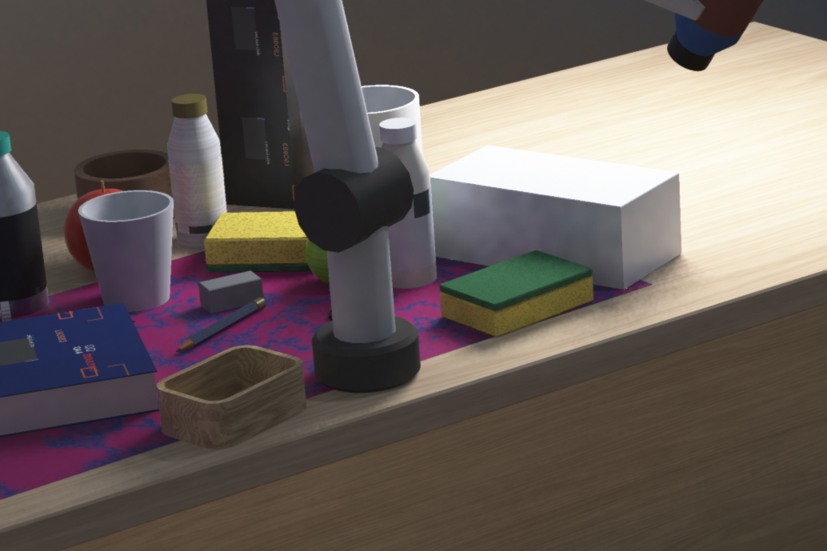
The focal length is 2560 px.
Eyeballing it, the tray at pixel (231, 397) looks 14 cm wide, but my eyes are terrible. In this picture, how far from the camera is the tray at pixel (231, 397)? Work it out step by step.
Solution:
True span ~ 11.3 cm
Edges: (162, 429), (302, 364)
Span in the image = sqrt((302 - 162)**2 + (429 - 364)**2) = 154 px
Distance from the camera = focal length * true span / span in the image = 2560 * 11.3 / 154 = 187.8 cm
